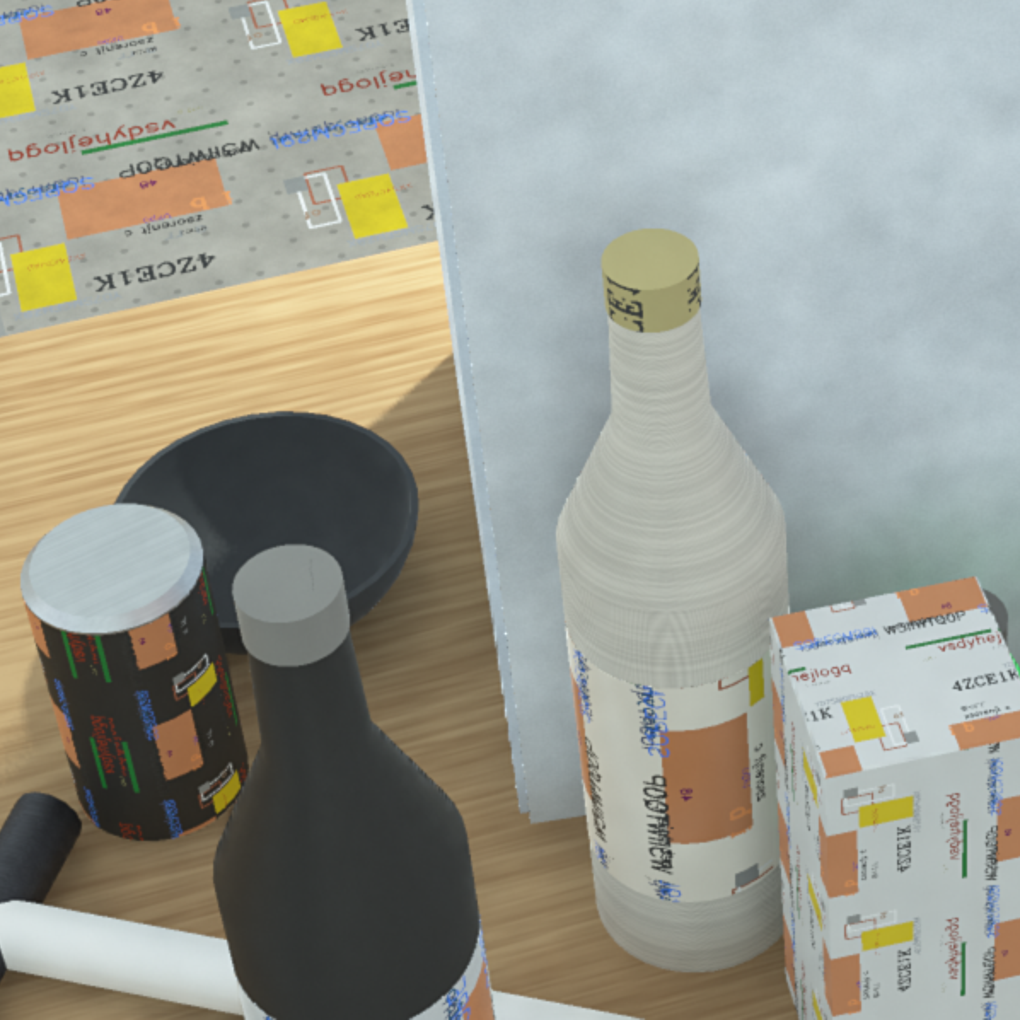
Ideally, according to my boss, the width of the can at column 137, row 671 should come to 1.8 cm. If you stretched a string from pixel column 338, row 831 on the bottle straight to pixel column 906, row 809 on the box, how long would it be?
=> 18.1 cm
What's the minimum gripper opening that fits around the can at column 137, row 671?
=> 6.4 cm
